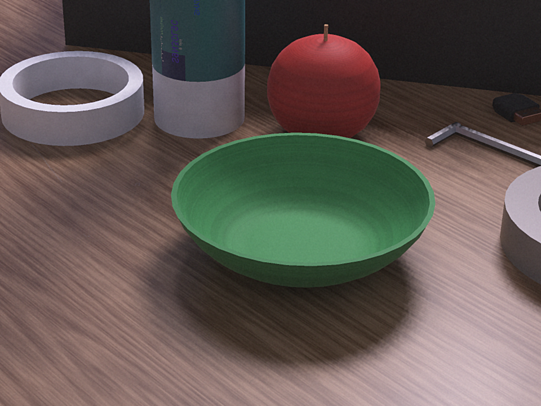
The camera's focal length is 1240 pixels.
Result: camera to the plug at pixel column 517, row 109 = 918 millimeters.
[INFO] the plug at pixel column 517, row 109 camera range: 918 millimeters
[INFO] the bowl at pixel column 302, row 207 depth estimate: 801 millimeters
